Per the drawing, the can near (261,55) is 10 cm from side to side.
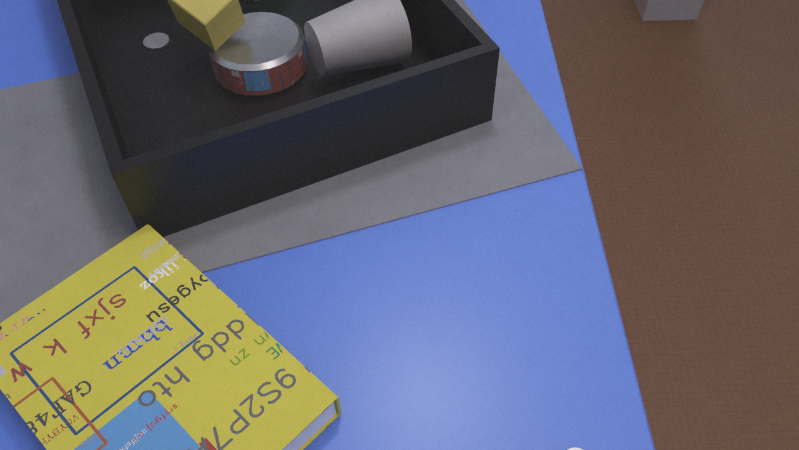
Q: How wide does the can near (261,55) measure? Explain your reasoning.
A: Actual span ≈ 10.0 cm (as stated)
So the width is 10.0 cm.
